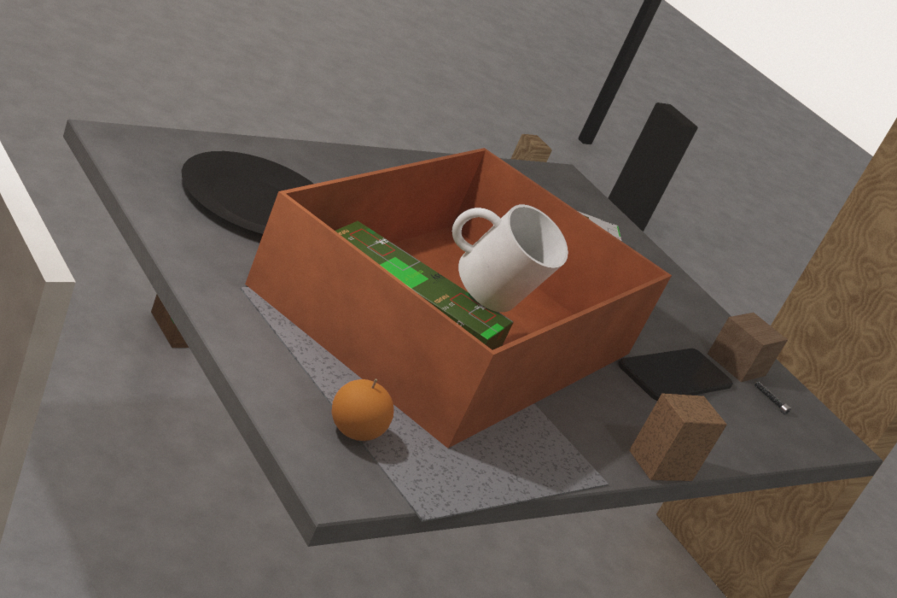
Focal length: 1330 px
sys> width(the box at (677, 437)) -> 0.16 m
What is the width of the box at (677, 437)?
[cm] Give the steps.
True size ≈ 16.0 cm (as stated)
No estimate is needed, so the answer is 16.0 cm.
